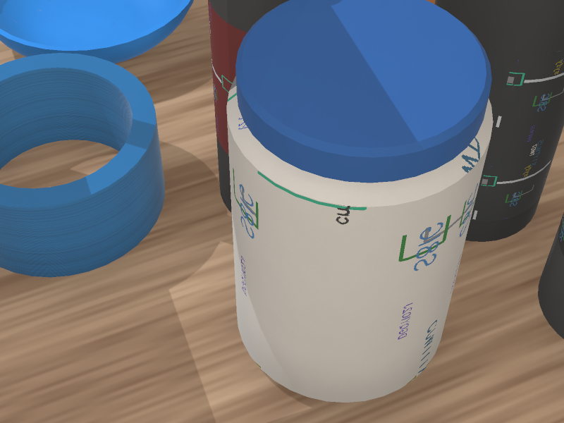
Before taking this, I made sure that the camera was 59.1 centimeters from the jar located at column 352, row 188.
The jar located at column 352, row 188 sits 59.1 centimeters from the camera.
